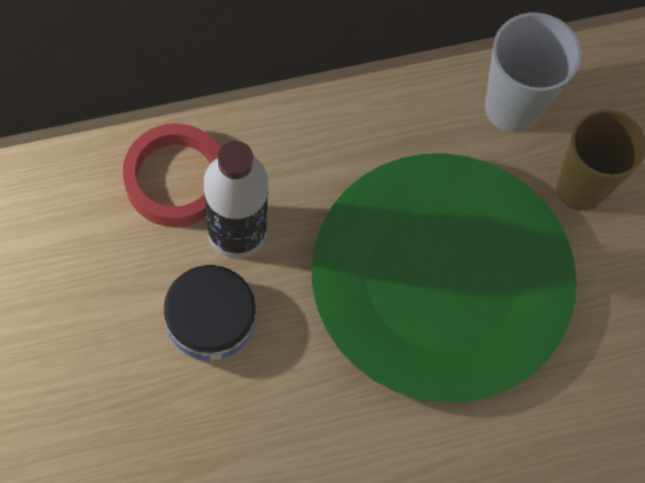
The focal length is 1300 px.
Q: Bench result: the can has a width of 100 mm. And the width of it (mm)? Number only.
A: 100
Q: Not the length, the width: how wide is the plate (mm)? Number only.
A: 297
